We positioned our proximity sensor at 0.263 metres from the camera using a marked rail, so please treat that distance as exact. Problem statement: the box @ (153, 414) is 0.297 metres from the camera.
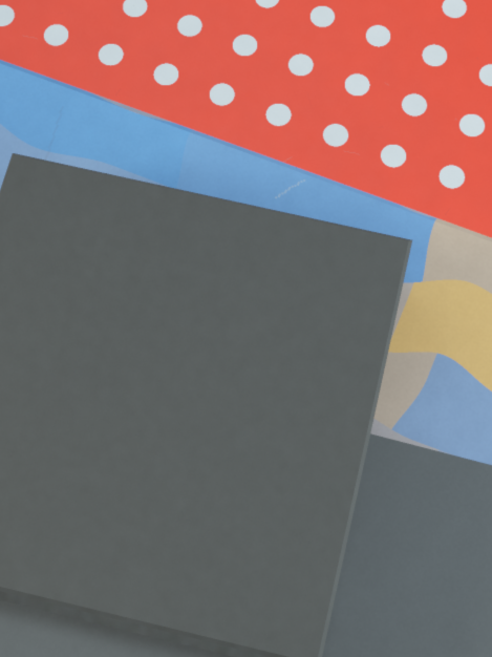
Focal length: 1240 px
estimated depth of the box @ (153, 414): 0.297 metres
